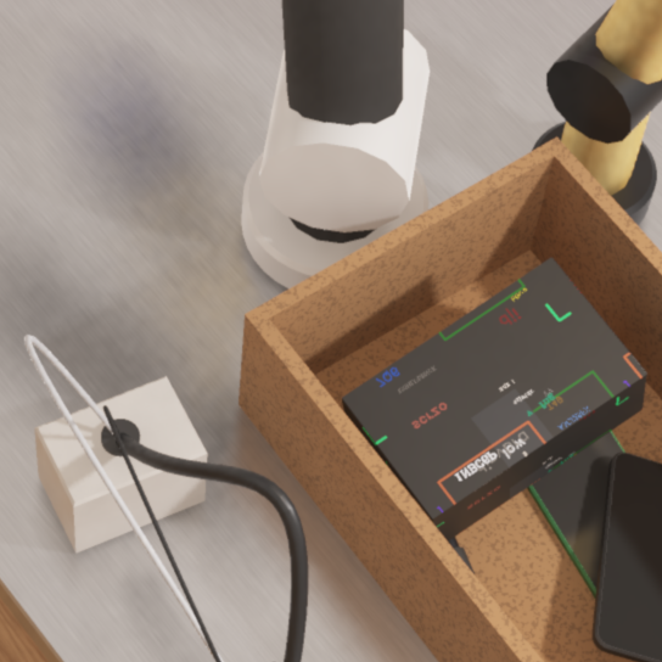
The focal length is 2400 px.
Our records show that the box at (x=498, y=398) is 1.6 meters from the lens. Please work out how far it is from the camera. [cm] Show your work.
Depth = 160.0 cm (from the question)
No estimate is needed, so the answer is 160.0 cm.
